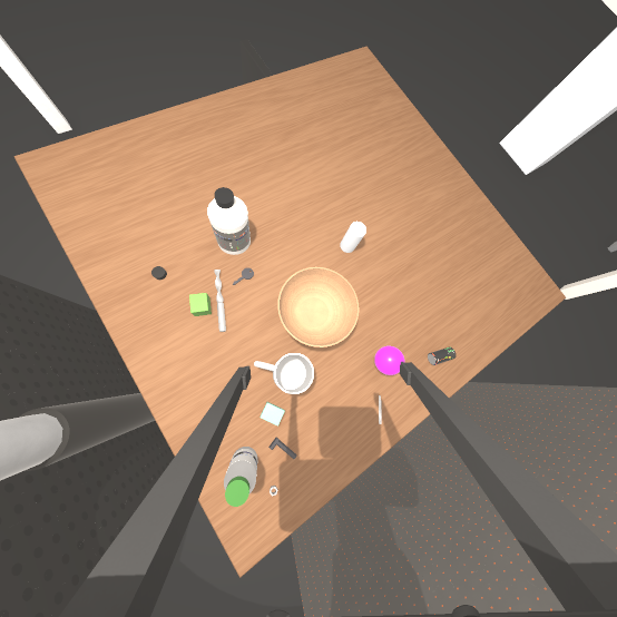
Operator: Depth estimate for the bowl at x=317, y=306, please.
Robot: 54.7 centimeters.
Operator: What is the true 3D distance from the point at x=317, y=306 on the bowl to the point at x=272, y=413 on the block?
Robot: 22.3 centimeters
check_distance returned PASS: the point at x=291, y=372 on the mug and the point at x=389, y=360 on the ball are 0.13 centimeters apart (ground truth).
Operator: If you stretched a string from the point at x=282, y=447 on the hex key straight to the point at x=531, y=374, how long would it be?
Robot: 162.2 centimeters or so.
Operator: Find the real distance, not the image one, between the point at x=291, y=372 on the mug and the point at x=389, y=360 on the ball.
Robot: 0.13 centimeters can't be right. It looks like about 18.7 centimeters.
